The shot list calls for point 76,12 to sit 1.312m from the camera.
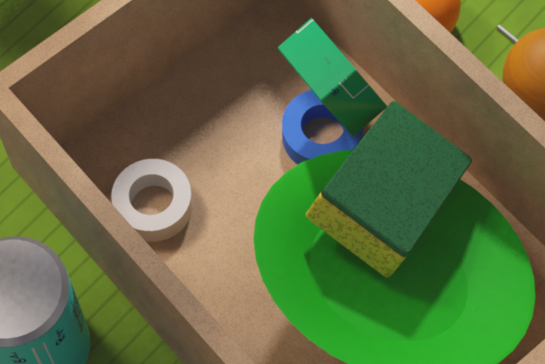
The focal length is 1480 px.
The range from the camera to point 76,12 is 1.135m.
